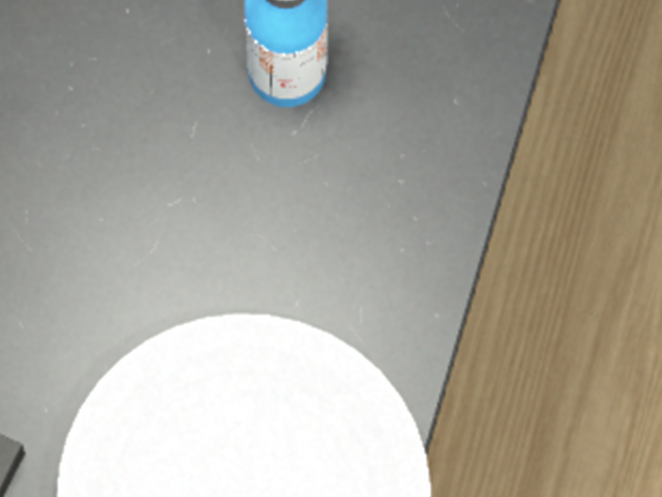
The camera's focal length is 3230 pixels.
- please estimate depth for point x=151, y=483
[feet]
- About 6.3 ft.
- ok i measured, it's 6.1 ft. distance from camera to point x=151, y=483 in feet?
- 6.1 ft.
